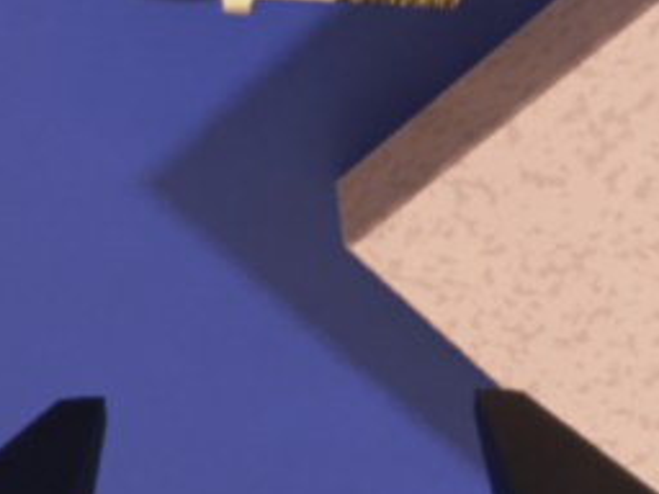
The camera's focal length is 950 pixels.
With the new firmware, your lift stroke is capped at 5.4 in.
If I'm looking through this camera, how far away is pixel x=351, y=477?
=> 8.1 in
